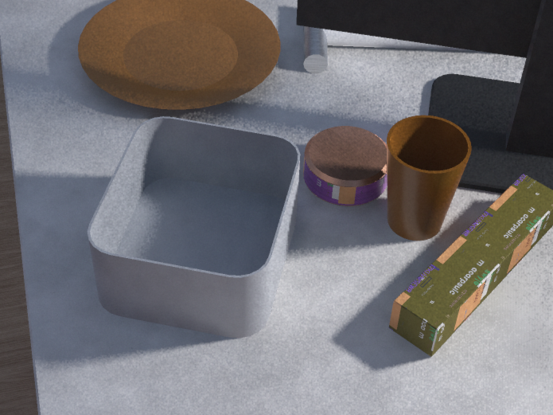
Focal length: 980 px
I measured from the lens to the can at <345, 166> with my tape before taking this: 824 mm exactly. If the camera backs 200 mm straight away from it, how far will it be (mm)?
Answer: 1024 mm
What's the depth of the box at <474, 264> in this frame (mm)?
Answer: approximately 748 mm
